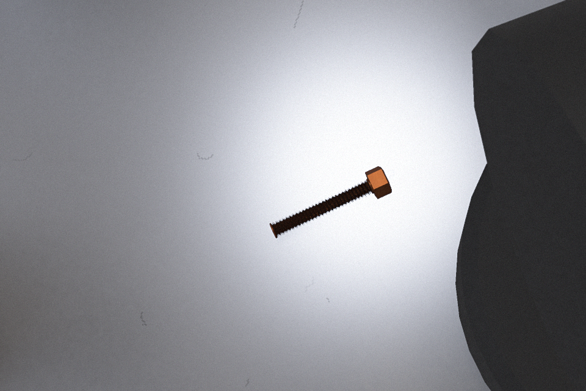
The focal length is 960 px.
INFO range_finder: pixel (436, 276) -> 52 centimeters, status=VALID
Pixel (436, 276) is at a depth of 52 centimeters.
